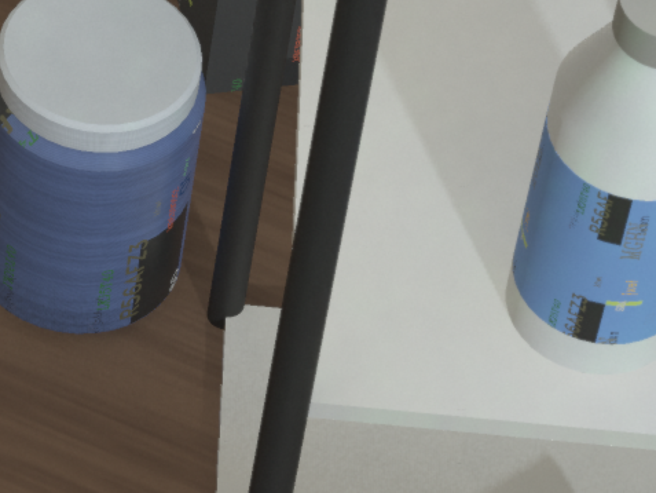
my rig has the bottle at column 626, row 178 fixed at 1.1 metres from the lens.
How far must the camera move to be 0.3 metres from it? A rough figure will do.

0.8 metres

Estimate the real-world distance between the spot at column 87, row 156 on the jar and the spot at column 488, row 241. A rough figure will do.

roughly 0.2 metres

